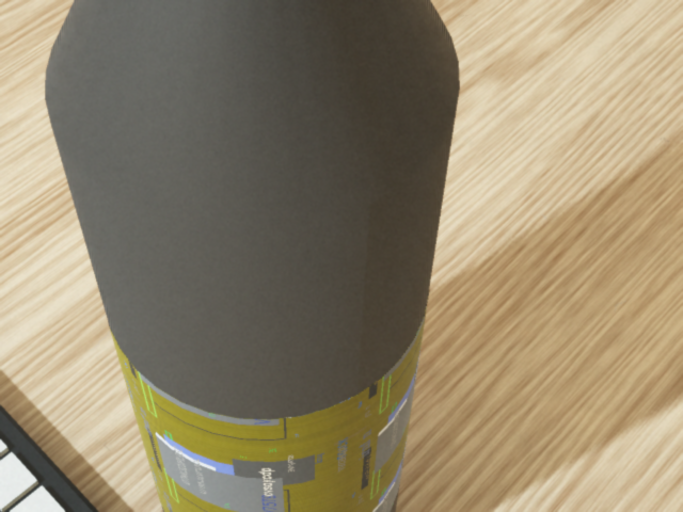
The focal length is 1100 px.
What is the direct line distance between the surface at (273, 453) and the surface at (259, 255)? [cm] Somewhere around 8.9 centimeters.
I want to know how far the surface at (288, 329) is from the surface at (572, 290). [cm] About 26.9 centimeters, straight-line.
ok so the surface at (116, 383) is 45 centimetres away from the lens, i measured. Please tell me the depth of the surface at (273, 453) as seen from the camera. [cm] The camera is 28.6 centimeters from the surface at (273, 453).
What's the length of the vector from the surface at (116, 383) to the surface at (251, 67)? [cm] 28.1 centimeters
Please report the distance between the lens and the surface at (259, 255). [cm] Depth: 21.4 centimeters.
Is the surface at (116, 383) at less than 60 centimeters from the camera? yep
